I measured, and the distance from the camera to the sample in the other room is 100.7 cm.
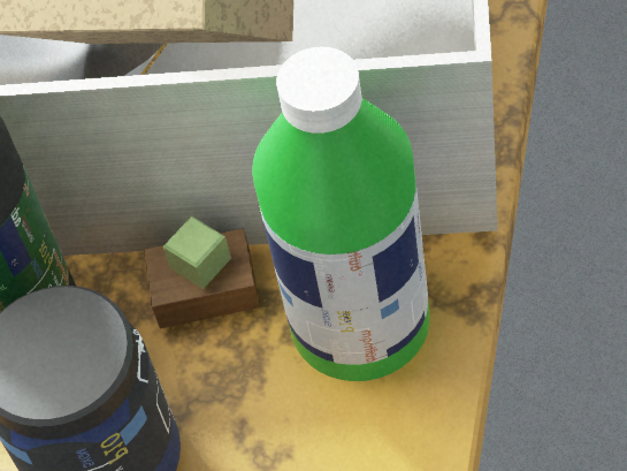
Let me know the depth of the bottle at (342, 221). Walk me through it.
Actual size ≈ 6.1 cm
Edges: (265, 231), (416, 195)
Size in pixels = √((416 − 265)² + (231 − 195)²) = 155 px
Focal length ≈ 1620 px
Depth = focal length × actual size / size in pixels = 1620 × 6.1 / 155 = 63.8 cm
